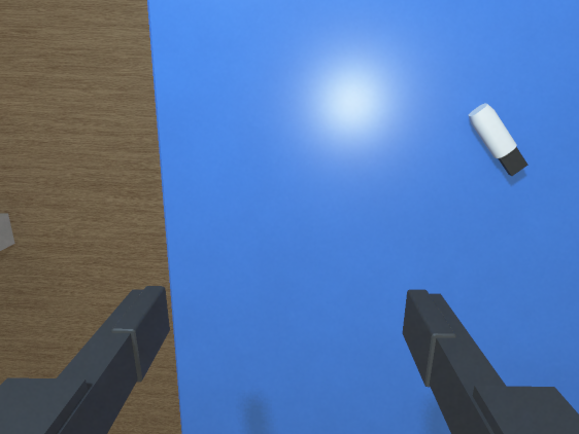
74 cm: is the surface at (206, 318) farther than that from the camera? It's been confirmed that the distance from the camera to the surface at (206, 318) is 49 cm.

no

